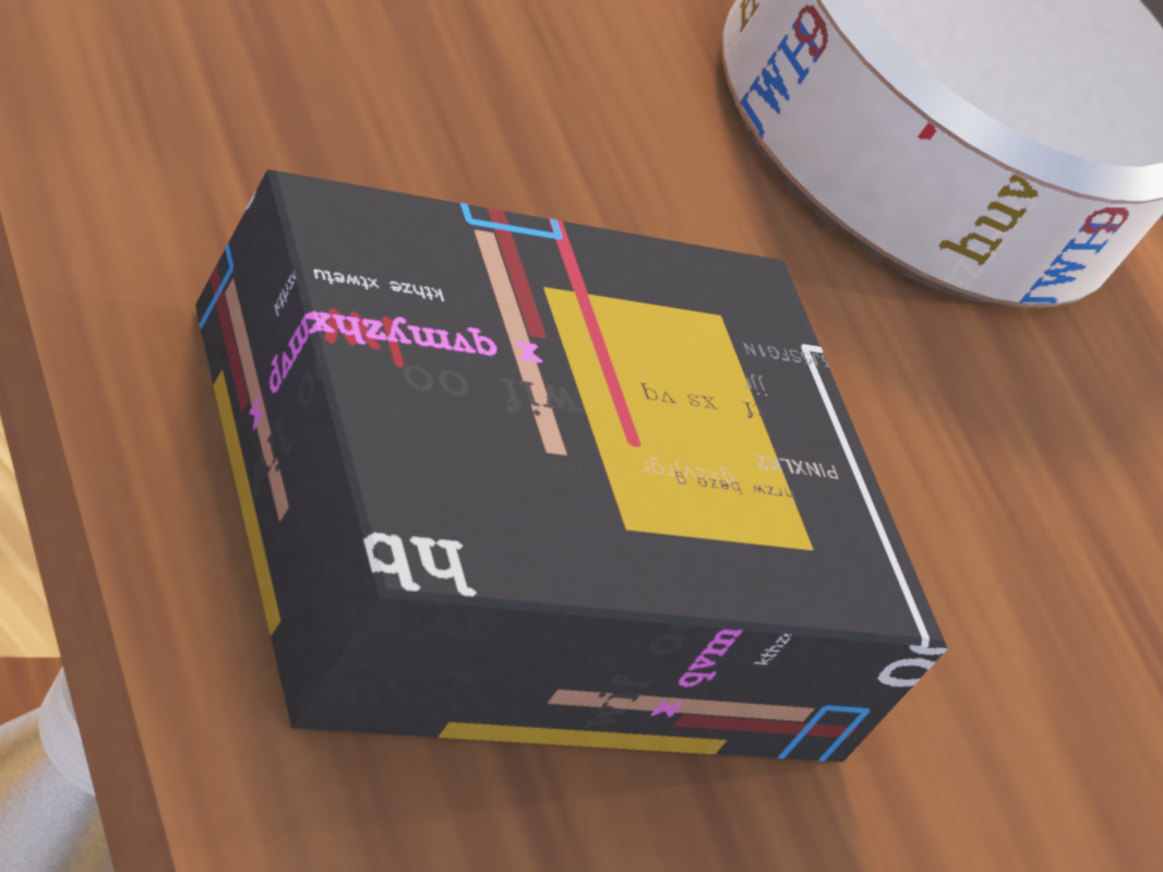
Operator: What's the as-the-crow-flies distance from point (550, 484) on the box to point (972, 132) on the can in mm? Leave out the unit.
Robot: 135
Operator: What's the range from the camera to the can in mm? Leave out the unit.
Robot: 426
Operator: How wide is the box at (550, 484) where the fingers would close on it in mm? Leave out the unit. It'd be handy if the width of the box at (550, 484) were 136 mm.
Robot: 90
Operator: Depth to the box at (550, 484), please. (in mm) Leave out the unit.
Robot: 326
